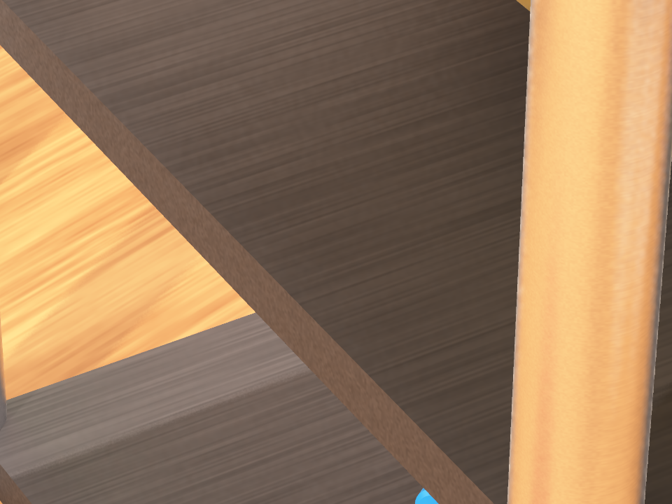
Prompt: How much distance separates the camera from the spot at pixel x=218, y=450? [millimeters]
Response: About 744 millimeters

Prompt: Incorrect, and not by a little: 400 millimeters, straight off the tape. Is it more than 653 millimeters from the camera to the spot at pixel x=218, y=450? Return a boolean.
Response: False

